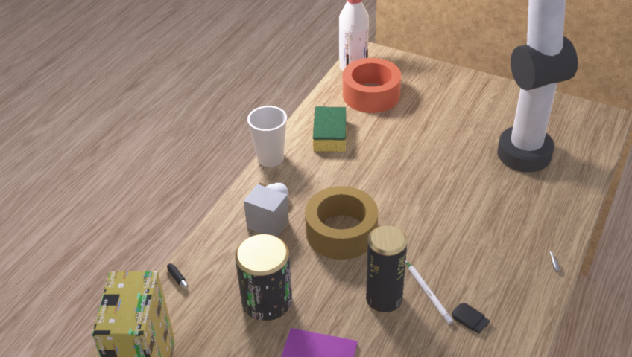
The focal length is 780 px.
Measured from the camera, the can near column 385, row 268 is 105 cm away.
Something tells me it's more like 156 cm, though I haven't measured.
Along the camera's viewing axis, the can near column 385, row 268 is 105 cm out.
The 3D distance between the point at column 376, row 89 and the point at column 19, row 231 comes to 116 cm.
